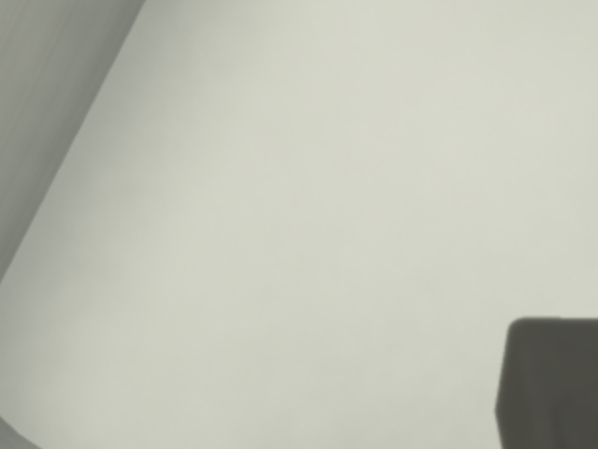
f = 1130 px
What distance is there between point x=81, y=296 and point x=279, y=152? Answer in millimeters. 60 millimeters
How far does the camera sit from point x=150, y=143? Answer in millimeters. 264 millimeters
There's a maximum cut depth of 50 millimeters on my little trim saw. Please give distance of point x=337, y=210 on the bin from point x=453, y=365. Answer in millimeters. 43 millimeters
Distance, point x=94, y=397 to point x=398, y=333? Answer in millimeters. 76 millimeters
